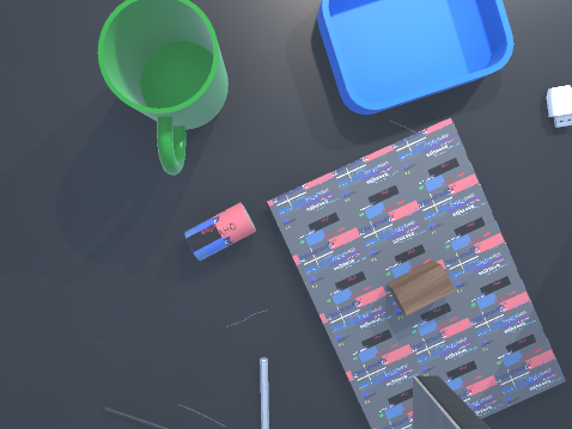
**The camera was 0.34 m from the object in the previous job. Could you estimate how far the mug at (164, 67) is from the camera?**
around 0.366 m

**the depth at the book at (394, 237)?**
around 0.382 m

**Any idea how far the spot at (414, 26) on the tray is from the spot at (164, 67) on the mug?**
around 0.2 m

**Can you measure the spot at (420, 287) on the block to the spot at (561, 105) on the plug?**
around 0.182 m

